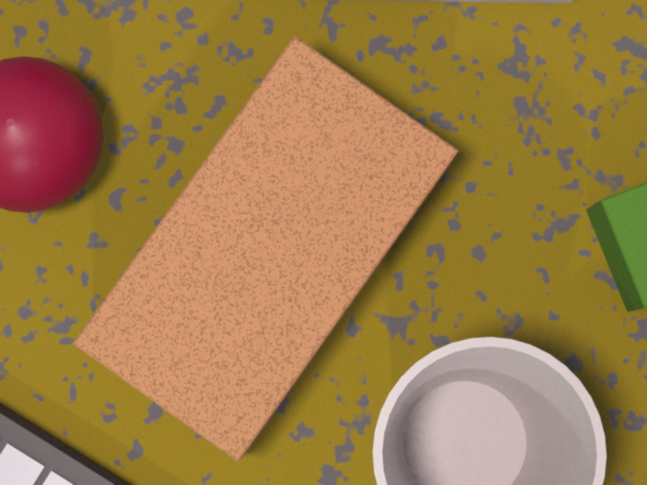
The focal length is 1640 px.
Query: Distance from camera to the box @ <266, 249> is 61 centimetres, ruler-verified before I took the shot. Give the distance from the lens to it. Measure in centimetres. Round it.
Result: 61 centimetres
